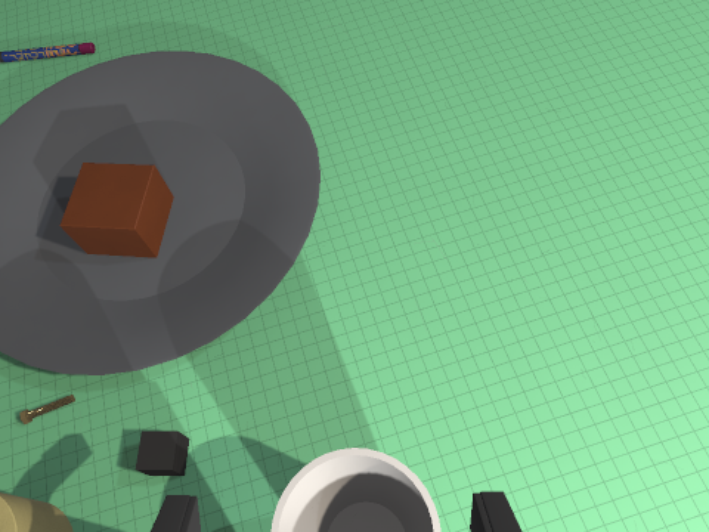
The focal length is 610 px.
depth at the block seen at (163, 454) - 33 centimetres
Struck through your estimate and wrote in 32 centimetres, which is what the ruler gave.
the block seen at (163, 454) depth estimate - 32 centimetres
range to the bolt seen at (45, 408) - 35 centimetres
